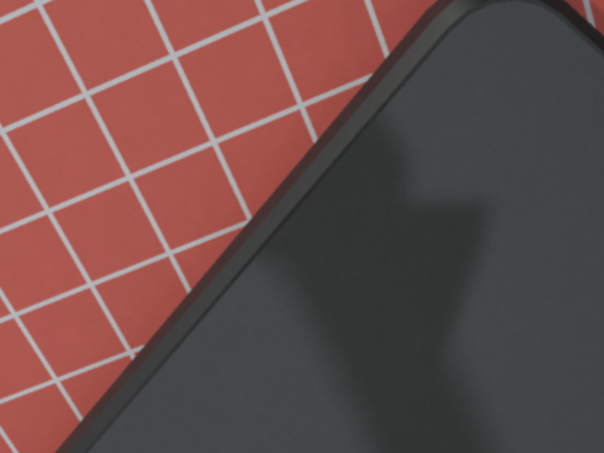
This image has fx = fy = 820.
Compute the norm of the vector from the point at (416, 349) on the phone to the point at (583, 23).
4.7 centimeters

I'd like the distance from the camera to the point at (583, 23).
9.8 centimeters

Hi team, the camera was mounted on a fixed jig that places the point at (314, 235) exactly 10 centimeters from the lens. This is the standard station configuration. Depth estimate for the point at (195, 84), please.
9.9 centimeters

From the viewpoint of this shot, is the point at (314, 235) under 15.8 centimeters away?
yes

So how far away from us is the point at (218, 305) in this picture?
10.3 centimeters

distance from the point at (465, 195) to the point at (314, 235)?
1.9 centimeters

